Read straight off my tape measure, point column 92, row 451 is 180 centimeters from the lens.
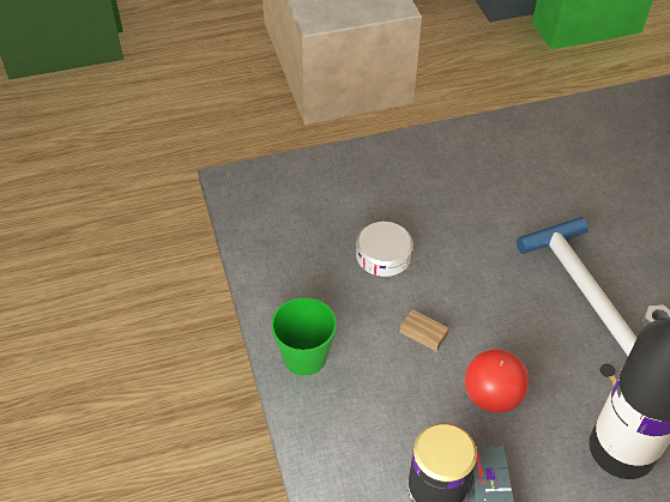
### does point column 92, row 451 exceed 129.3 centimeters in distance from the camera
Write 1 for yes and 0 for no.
1

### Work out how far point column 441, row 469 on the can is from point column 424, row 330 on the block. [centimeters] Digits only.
26.2

